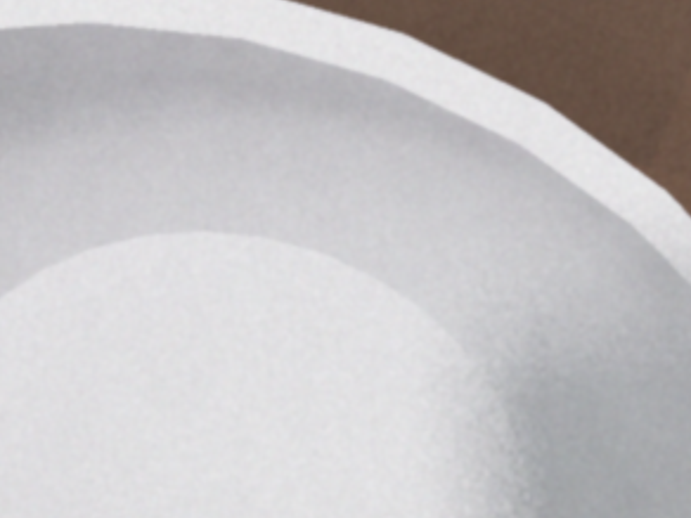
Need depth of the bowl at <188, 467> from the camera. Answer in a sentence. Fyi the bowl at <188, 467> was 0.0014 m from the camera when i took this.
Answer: Roughly 0.14 m. The 0.0014 m figure must have the wrong number or unit.
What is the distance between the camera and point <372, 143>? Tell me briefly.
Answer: Looks like 0.114 m.
